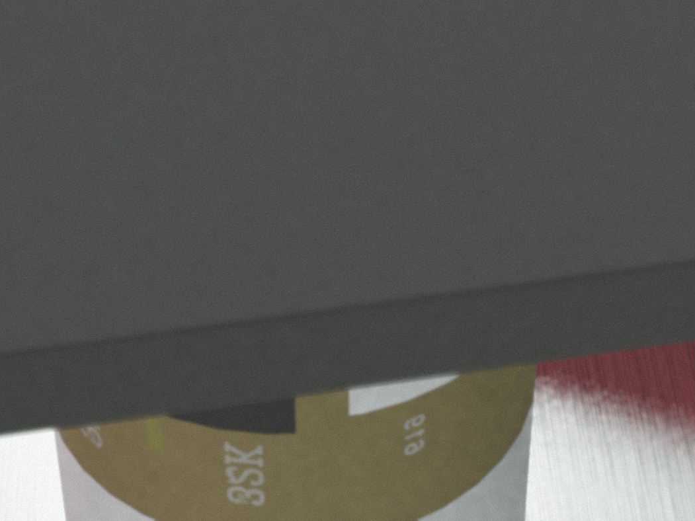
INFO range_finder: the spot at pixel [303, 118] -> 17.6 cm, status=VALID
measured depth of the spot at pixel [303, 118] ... 17.6 cm
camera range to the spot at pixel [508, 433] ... 31.5 cm
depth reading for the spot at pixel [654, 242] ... 19.2 cm
